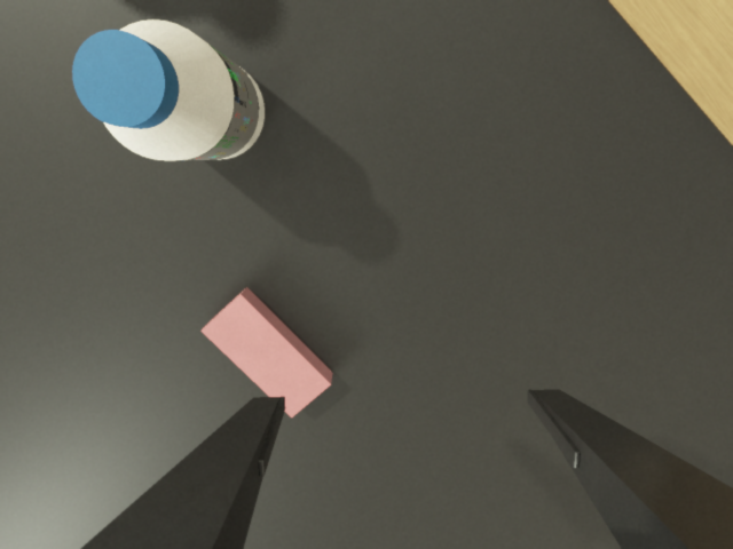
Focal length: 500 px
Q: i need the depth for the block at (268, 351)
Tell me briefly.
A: The depth is 11.2 in.
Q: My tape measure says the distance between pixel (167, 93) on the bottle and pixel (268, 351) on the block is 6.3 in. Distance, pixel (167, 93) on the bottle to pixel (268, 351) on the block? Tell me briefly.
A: I'll go with the given 6.3 in.
